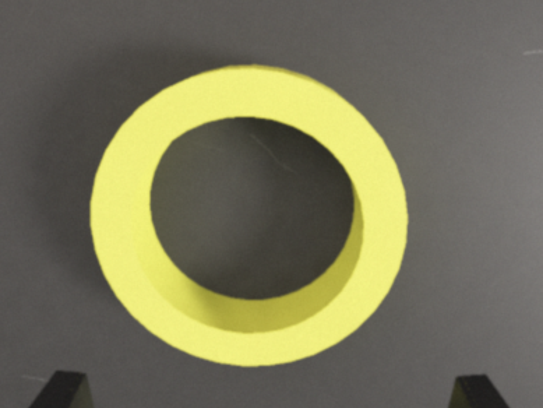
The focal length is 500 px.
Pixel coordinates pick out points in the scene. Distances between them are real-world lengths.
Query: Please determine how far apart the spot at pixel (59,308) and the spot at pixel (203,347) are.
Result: 0.07 metres
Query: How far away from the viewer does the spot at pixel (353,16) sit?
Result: 0.16 metres
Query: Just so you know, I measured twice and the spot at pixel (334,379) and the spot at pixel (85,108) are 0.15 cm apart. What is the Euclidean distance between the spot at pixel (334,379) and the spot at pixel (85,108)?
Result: About 0.15 metres, going by the photo. Is 0.15 cm a typo?
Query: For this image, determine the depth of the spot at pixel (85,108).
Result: 0.17 metres
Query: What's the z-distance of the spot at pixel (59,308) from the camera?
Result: 0.2 metres
